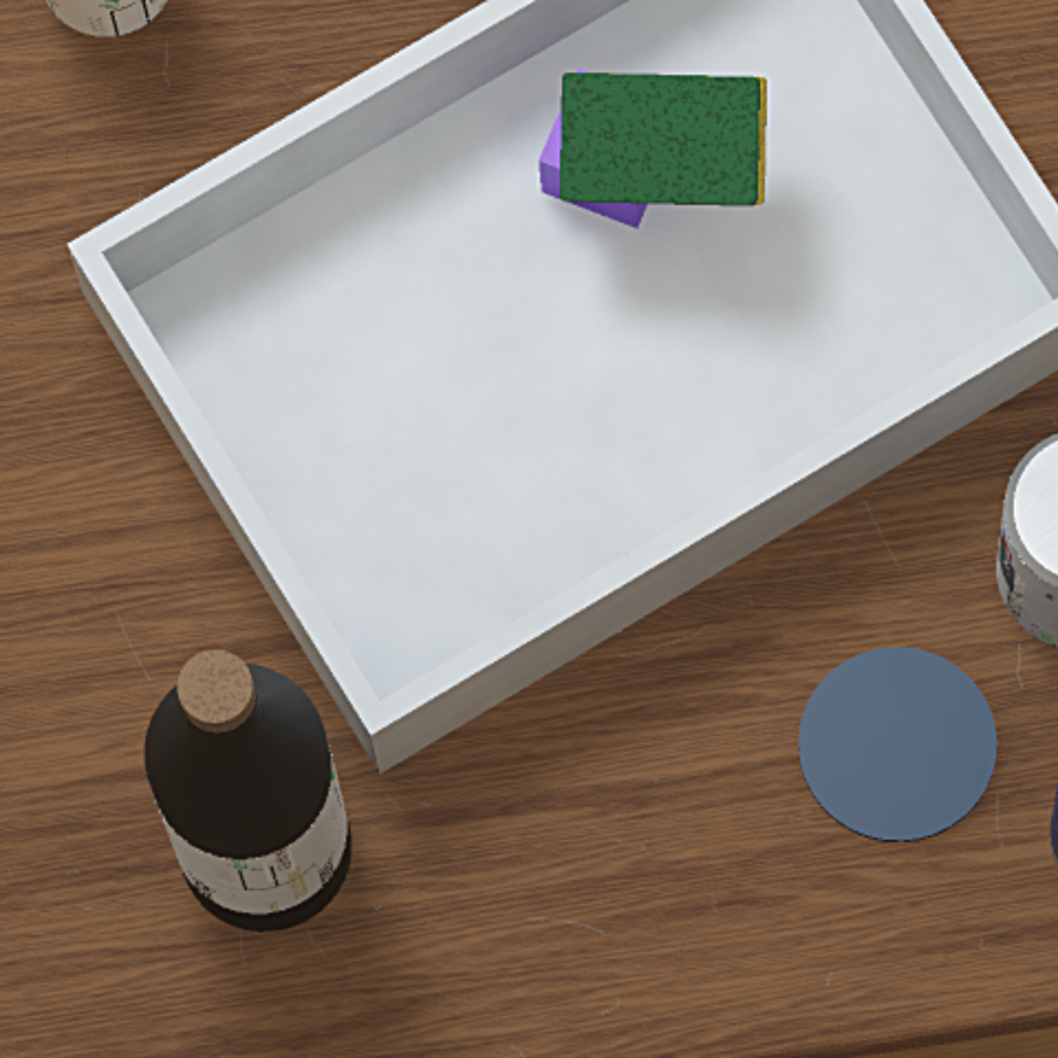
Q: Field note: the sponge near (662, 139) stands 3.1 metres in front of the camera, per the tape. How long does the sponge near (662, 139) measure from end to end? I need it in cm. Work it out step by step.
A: Depth: about 310.0 cm (your figure)
Edge pixels: (560, 136), (765, 141)
Apparent size = sqrt((765 - 560)^2 + (141 - 136)^2) = 205 px
Focal length: about 7070 px
Physical size = depth * apparent size / focal length = 310.0 * 205 / 7070 = 9.0 cm
